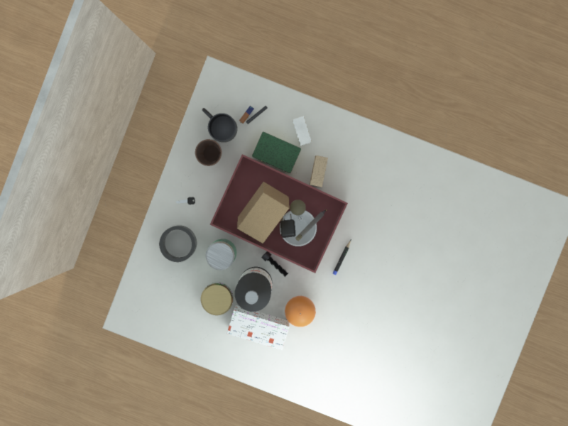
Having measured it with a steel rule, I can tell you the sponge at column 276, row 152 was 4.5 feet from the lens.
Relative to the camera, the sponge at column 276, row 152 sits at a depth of 4.5 feet.
